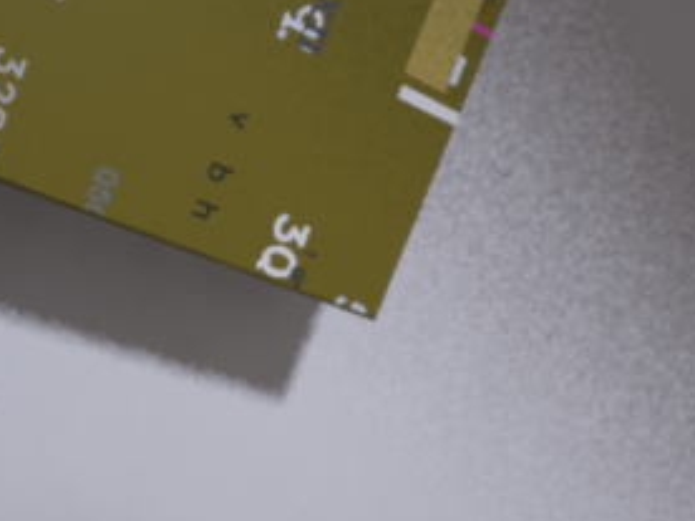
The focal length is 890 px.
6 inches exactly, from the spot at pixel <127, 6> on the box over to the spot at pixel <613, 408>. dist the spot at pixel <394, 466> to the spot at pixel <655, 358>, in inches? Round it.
Straight-line distance, the spot at pixel <394, 466> to the spot at pixel <655, 358>: 3 inches.
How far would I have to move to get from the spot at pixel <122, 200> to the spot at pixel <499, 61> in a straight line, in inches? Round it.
Going straight from the spot at pixel <122, 200> to the spot at pixel <499, 61> covers 4 inches.
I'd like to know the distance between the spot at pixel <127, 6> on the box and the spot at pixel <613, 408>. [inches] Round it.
From the spot at pixel <127, 6> on the box to the spot at pixel <613, 408> it is 6 inches.
